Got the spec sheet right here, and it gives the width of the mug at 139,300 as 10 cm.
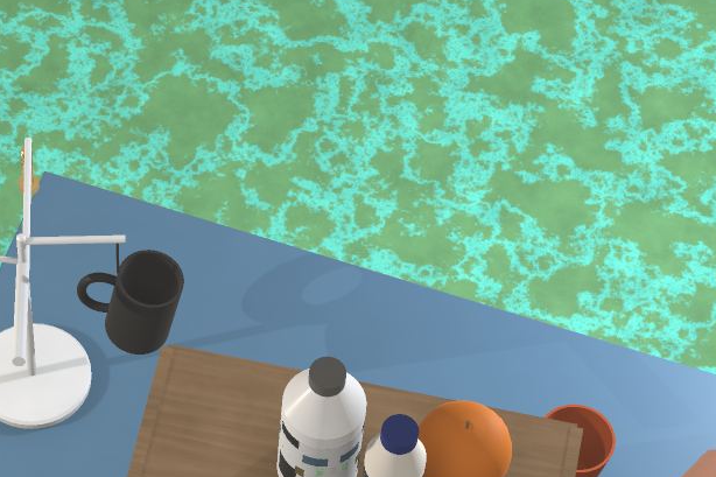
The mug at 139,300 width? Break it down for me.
Real span = 10.0 cm (as stated)
There's nothing to calculate: the width is 10.0 cm.
